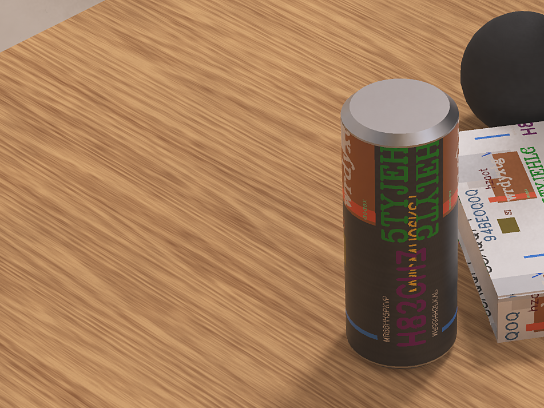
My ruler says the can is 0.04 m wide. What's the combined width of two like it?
0.08 m
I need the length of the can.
0.107 m
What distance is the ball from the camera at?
0.959 m
